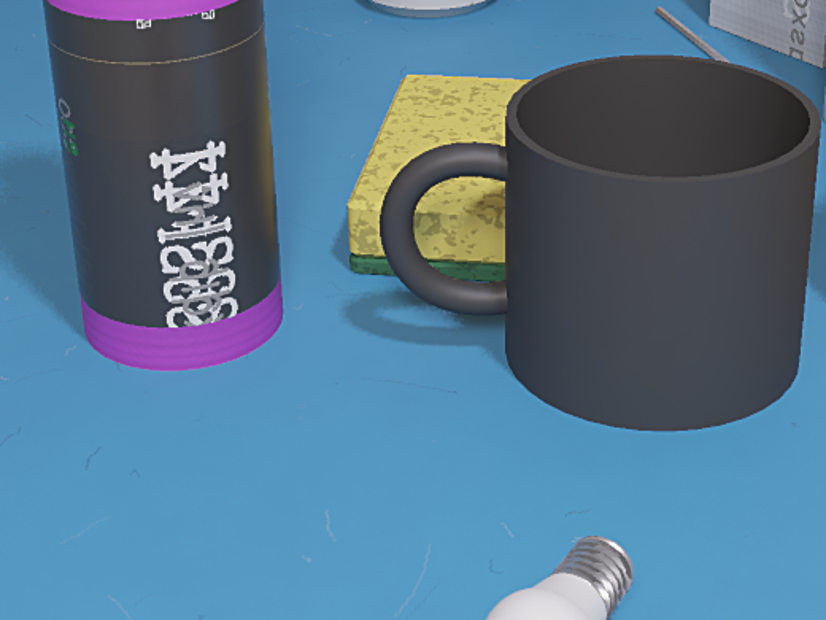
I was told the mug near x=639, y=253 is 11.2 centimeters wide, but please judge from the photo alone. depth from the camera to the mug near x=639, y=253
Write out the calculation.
Real span ~ 12.1 cm
Edge pixels: (379, 217), (807, 256)
Span in the image = sqrt((807 - 379)**2 + (256 - 217)**2) = 430 px
Focal length ~ 1790 px
Distance from the camera = focal length * real span / span in the image = 1790 * 12.1 / 430 = 50.4 cm
